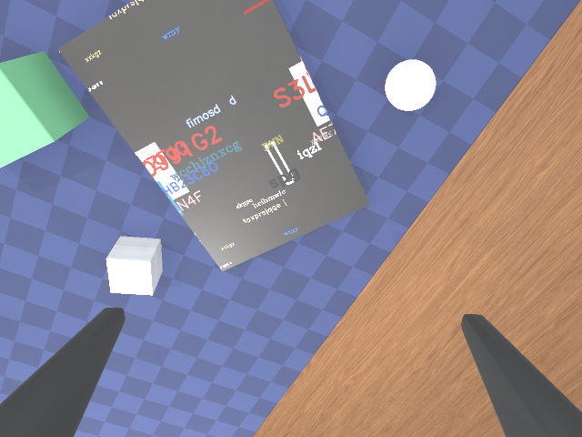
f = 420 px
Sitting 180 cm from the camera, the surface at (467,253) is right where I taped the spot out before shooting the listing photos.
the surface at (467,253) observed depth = 180 cm
